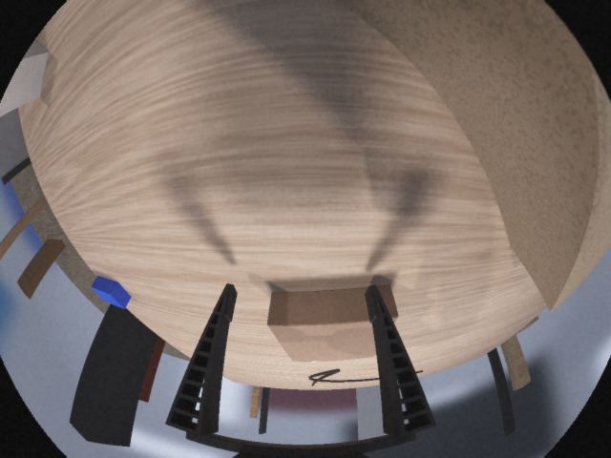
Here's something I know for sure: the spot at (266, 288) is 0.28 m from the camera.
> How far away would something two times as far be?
0.56 m
